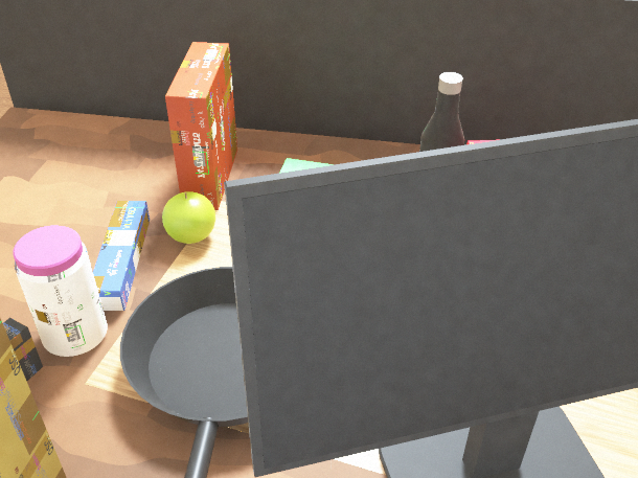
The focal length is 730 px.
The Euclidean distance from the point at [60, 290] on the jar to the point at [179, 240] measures 0.236 m.
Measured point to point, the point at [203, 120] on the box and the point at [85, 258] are 0.277 m apart.
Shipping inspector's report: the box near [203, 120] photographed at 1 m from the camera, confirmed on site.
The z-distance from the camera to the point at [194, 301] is 0.938 m.
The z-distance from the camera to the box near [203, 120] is 1 m.
